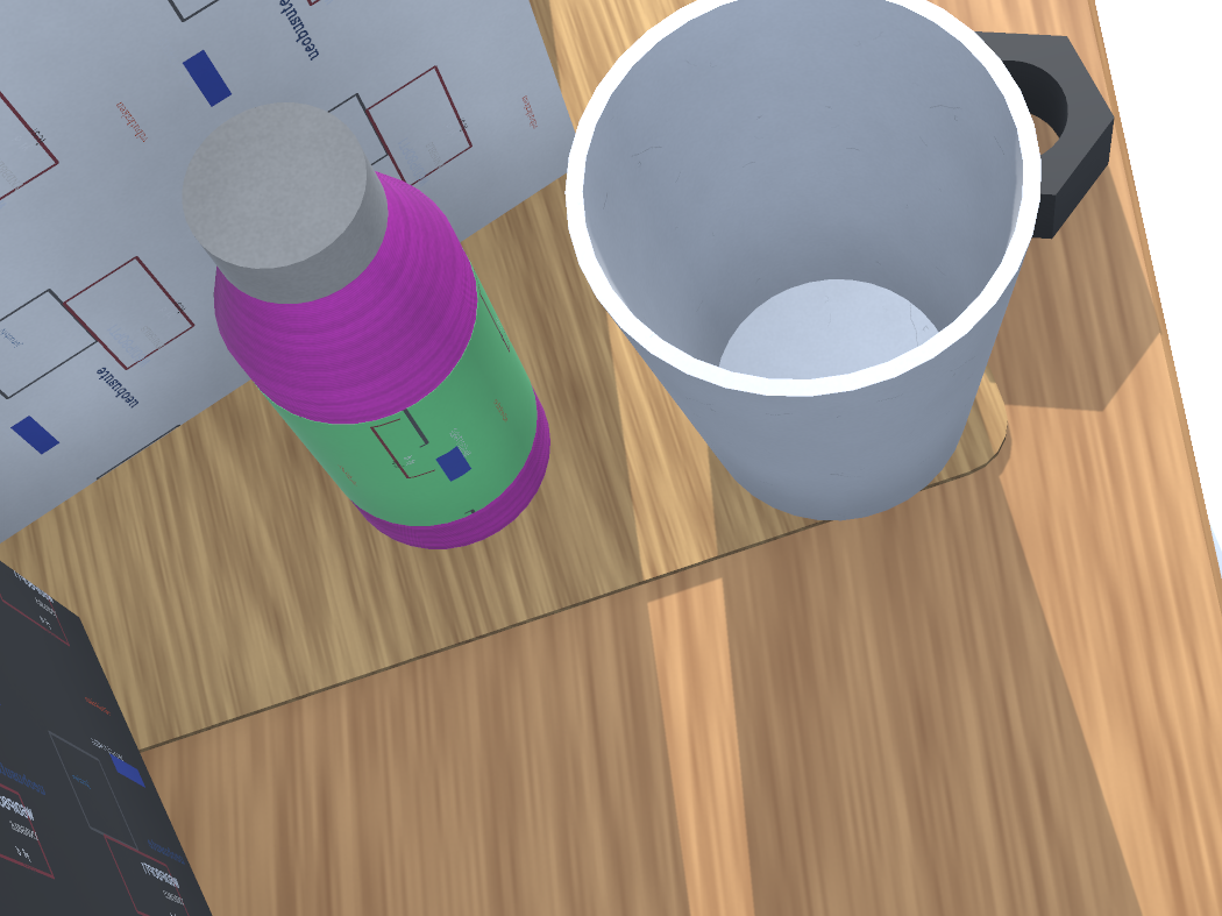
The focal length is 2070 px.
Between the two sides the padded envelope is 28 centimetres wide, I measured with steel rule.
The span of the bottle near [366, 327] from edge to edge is 4.3 centimetres.
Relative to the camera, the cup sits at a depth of 42.8 centimetres.
